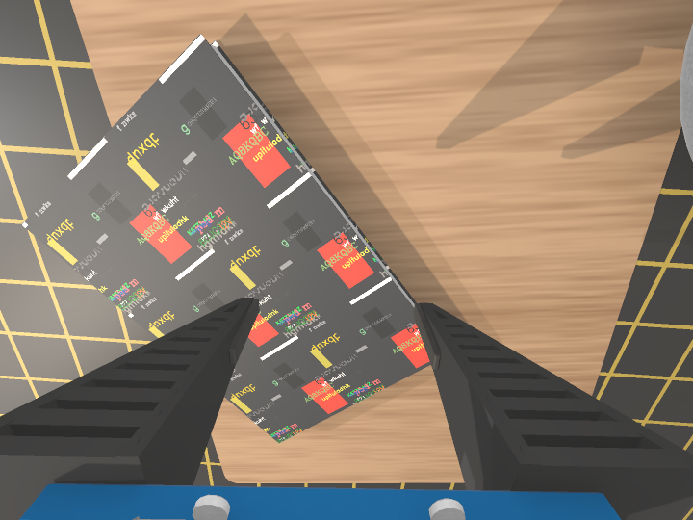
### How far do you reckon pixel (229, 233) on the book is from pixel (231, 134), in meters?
0.05

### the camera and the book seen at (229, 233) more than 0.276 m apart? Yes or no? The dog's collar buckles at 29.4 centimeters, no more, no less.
No.

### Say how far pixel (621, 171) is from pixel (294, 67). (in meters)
0.174

